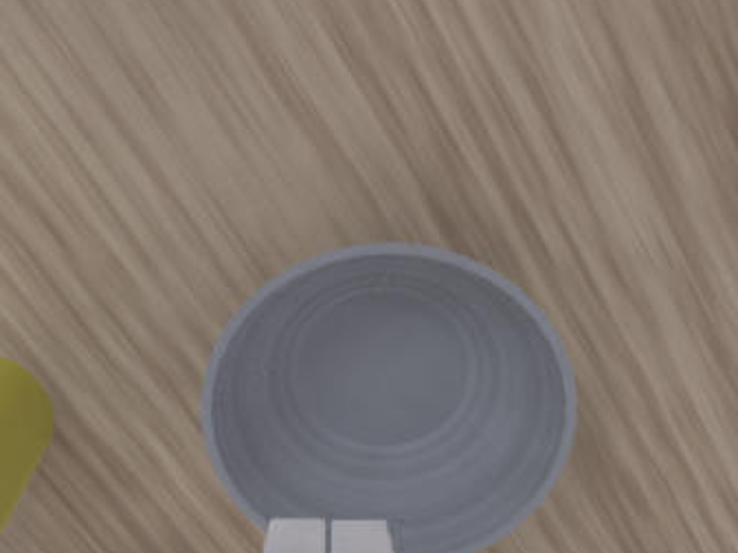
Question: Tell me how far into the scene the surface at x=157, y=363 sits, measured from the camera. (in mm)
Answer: 250

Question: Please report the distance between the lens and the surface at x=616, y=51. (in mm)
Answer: 220

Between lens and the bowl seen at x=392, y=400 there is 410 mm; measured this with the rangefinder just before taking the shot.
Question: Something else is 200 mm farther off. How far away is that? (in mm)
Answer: 610

